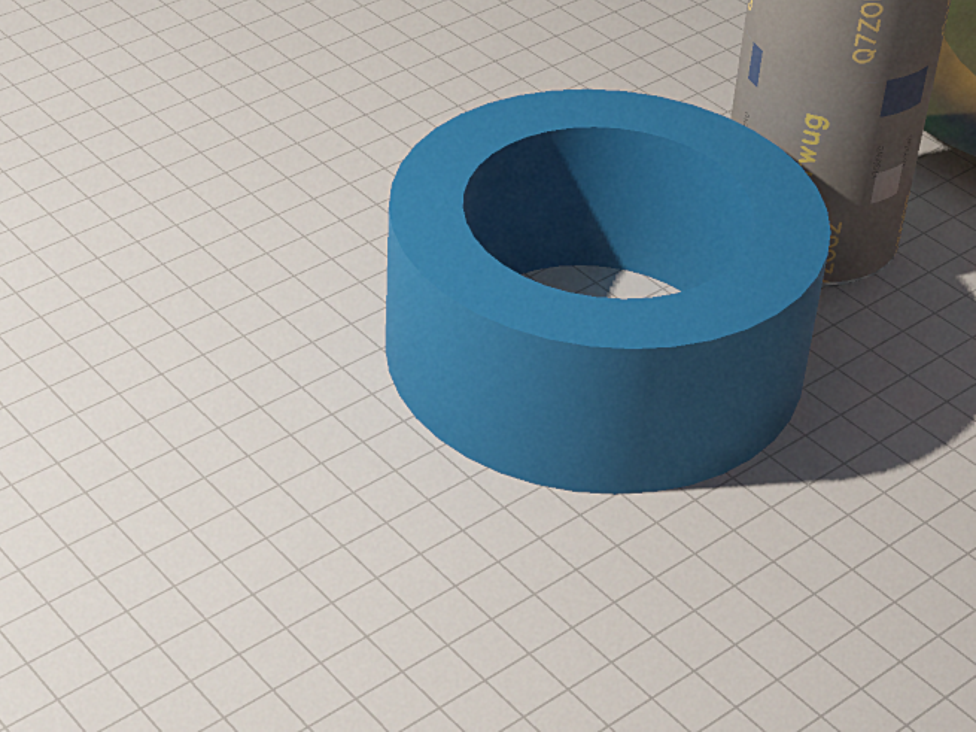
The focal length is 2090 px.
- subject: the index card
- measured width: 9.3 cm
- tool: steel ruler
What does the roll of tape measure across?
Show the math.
Distance from the camera ~ 53.4 cm
Edges: (388, 277), (816, 306)
Size in pixels = sqrt((816 - 388)**2 + (306 - 277)**2) = 429 px
Actual size = distance from the camera * size in pixels / focal length = 53.4 * 429 / 2090 = 11.0 cm
